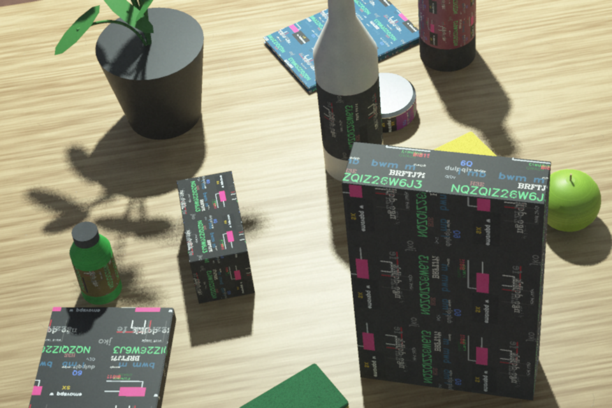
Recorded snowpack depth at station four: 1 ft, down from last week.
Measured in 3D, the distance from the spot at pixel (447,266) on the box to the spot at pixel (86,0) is 3 ft.
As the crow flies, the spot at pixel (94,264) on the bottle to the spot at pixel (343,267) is 1 ft.
